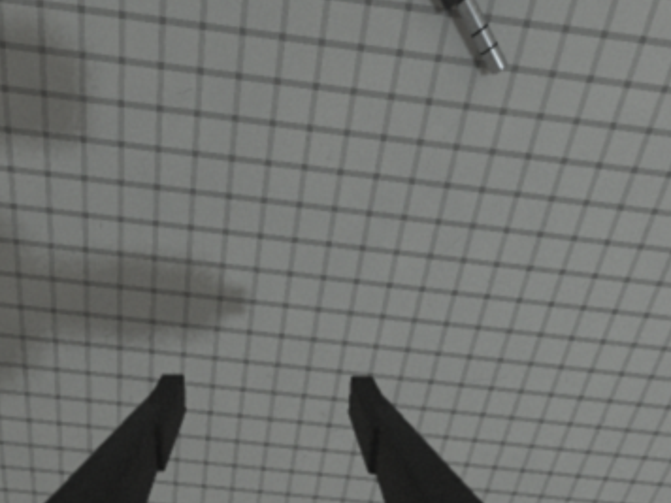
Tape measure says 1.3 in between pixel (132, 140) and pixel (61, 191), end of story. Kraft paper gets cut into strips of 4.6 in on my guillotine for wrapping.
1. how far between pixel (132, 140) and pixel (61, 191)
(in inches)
1.3 in.
